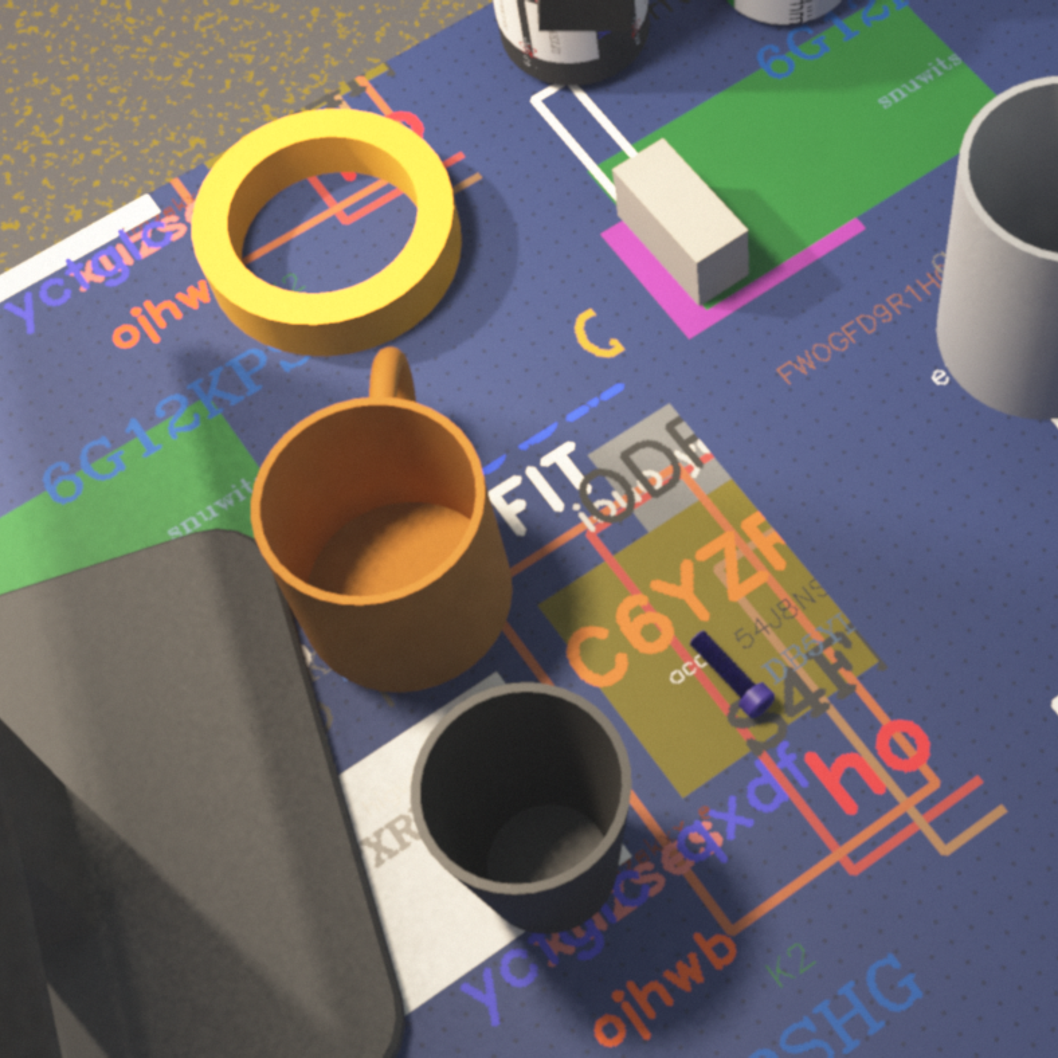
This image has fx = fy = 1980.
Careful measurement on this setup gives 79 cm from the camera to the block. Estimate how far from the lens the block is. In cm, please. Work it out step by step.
Depth = 79.0 cm (your figure)
There's nothing to calculate: the depth is 79.0 cm.
